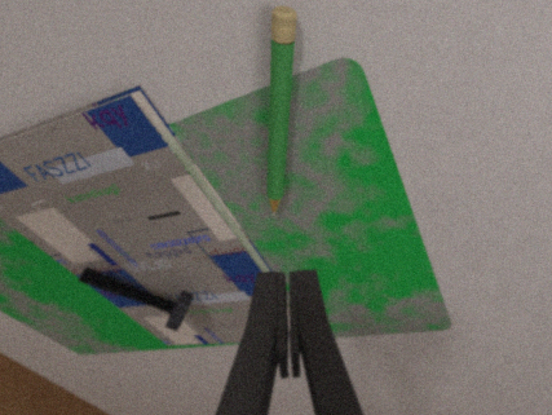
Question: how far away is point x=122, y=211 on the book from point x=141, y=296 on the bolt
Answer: 0.073m

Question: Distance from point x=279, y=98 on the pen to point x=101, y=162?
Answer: 0.108m

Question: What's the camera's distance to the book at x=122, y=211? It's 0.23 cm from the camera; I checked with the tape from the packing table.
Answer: That 0.23 cm doesn't fit this picture. I'd estimate 0.232m.

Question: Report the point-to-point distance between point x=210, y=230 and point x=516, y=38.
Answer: 0.178m

